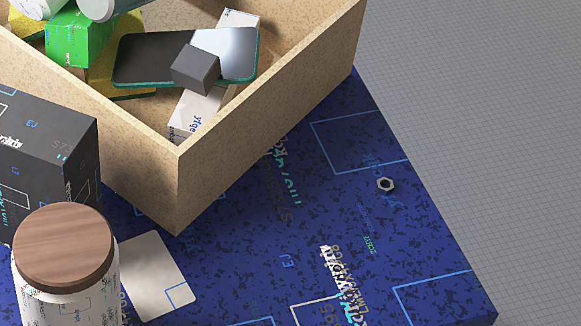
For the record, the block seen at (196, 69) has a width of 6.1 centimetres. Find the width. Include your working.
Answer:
True span = 6.1 cm (your figure)
There's nothing to calculate: the width is 6.1 cm.
